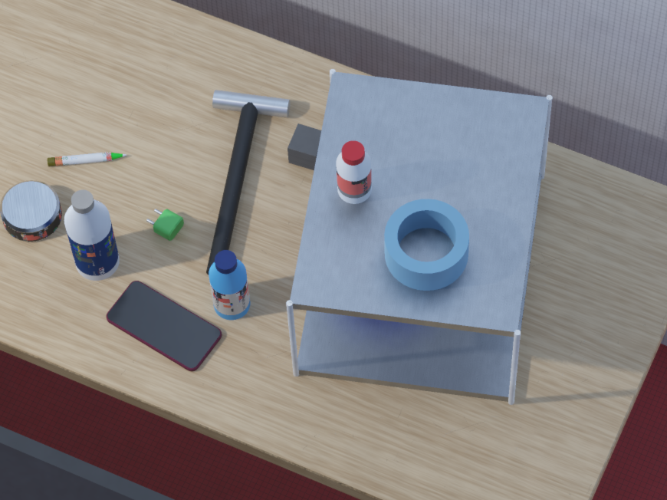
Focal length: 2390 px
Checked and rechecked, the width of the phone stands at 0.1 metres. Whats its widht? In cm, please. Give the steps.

True size ≈ 10.0 cm (as stated)
No estimate is needed, so the answer is 10.0 cm.
